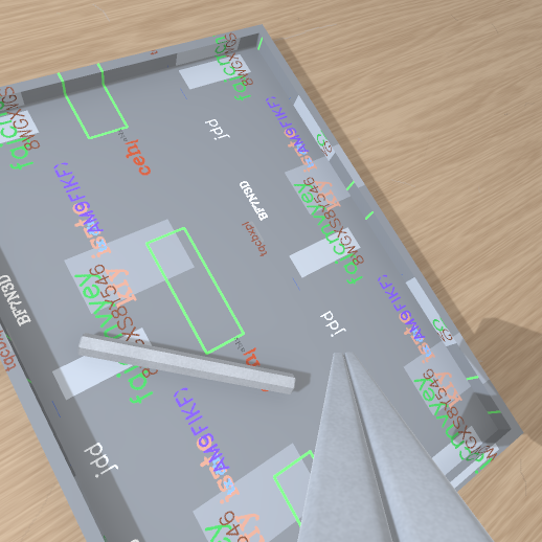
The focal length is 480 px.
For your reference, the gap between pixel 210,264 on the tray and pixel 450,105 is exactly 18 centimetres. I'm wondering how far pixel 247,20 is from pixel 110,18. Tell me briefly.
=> Straight-line distance, pixel 110,18 to pixel 247,20: 7 centimetres.
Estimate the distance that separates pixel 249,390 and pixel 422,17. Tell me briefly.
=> The straight-line distance between pixel 249,390 and pixel 422,17 is 26 centimetres.
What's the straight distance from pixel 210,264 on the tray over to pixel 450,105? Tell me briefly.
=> The direct distance between pixel 210,264 on the tray and pixel 450,105 works out to 18 centimetres.
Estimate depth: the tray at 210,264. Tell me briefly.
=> The range from the camera to the tray at 210,264 is 20 centimetres.
